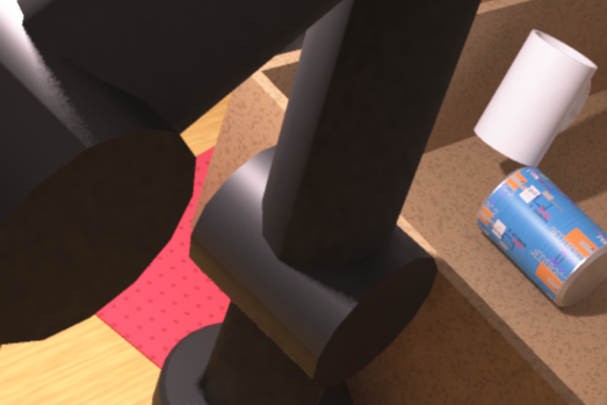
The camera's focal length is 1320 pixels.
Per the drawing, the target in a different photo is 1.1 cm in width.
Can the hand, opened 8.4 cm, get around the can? Yes.
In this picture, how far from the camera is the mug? Roughly 112.8 cm.
